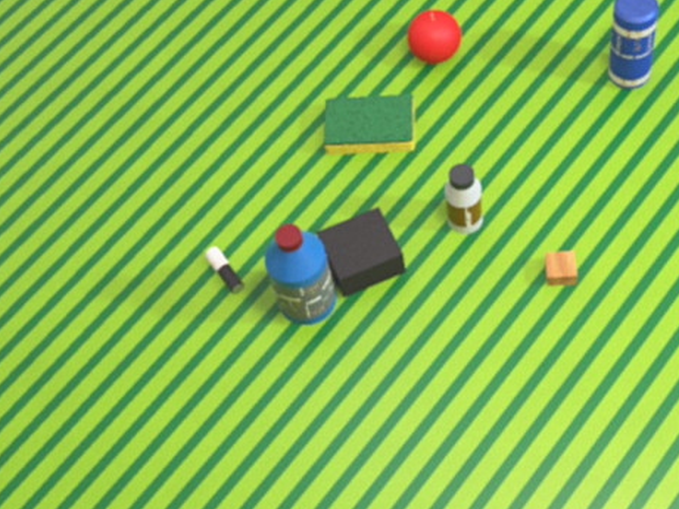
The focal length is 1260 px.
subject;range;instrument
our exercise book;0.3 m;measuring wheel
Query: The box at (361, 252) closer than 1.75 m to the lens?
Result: Yes
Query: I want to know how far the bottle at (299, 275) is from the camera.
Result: 1.4 m
